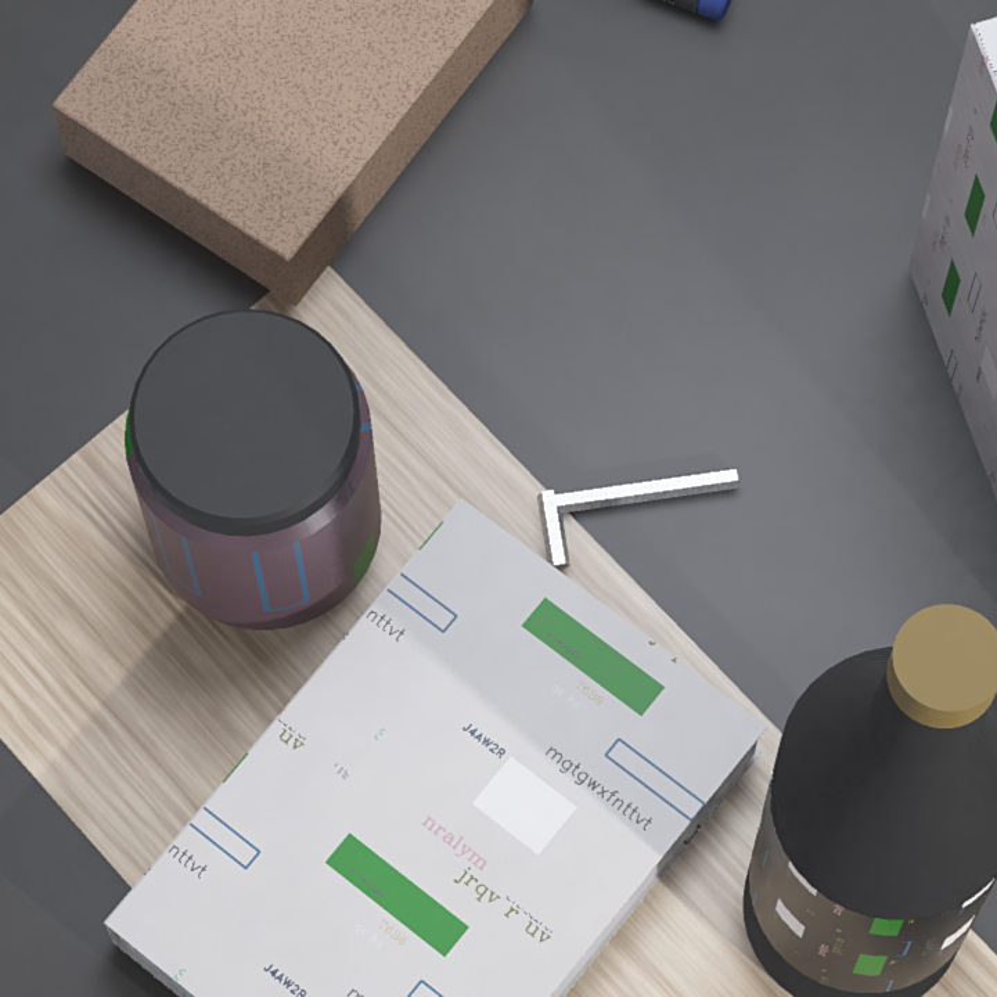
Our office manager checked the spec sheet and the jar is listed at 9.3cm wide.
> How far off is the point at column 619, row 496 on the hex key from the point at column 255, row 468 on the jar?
about 18.9cm
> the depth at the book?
about 142.8cm
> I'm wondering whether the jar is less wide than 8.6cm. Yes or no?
no
